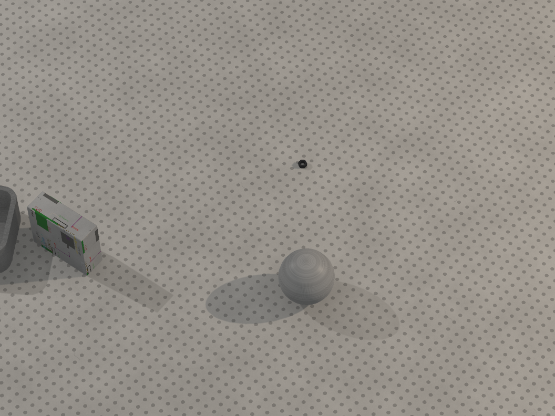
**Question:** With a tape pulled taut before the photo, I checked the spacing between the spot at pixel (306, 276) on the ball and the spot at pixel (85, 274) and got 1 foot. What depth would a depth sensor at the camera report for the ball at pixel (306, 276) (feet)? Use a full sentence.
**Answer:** The ball at pixel (306, 276) sits 8.5 feet from the camera.

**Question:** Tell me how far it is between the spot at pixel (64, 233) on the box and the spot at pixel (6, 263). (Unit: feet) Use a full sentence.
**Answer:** The distance from the spot at pixel (64, 233) on the box to the spot at pixel (6, 263) is 0.3 feet.

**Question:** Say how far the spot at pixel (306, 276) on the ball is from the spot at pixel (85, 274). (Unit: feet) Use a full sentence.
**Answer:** The direct distance between the spot at pixel (306, 276) on the ball and the spot at pixel (85, 274) works out to 1 foot.

